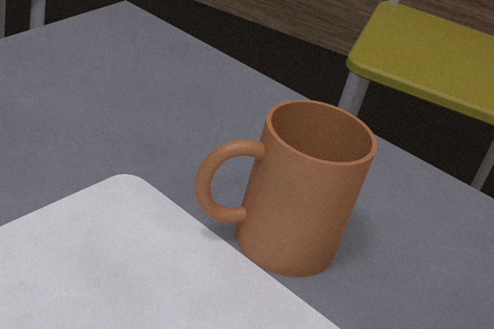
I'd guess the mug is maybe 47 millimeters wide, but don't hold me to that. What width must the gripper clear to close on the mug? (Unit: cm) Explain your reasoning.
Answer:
Distance from the camera ≈ 45.0 cm
Edges: (210, 152), (353, 208)
Span in pixels = √((353 - 210)² + (208 - 152)²) = 154 px
Focal length ≈ 740 px
Physical span = distance from the camera × span in pixels / focal length = 45.0 × 154 / 740 = 9.4 cm
